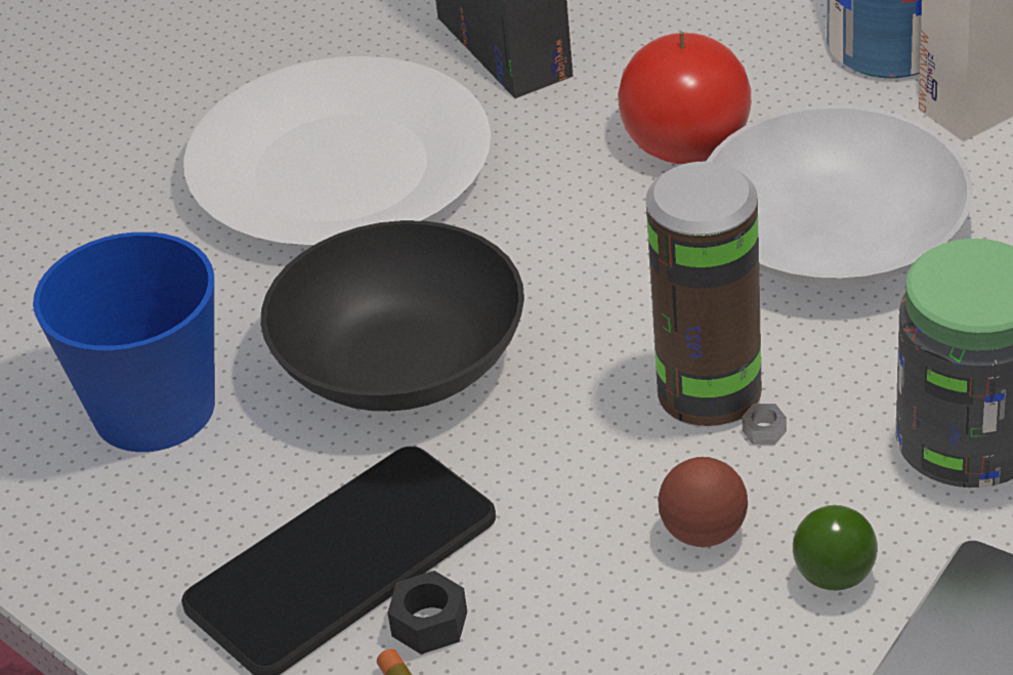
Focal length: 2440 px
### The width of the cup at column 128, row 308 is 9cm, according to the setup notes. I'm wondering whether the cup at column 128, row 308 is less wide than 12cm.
yes

